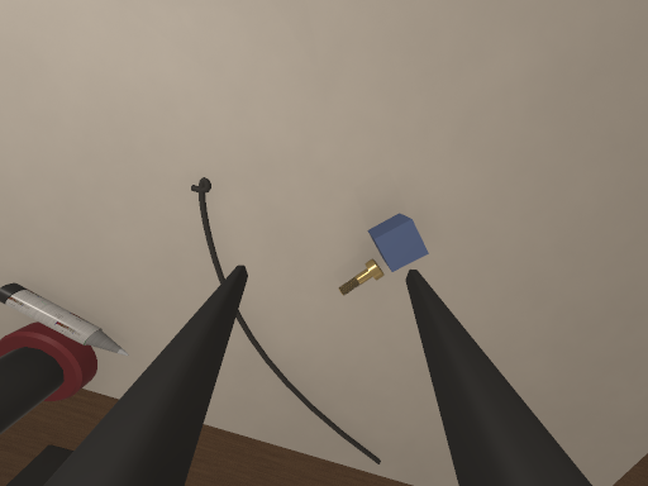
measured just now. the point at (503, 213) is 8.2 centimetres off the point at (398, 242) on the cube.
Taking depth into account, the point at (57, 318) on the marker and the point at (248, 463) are 118.2 centimetres apart.
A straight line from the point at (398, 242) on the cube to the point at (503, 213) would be 8.2 centimetres long.
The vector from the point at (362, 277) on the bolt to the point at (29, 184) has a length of 23.6 centimetres.
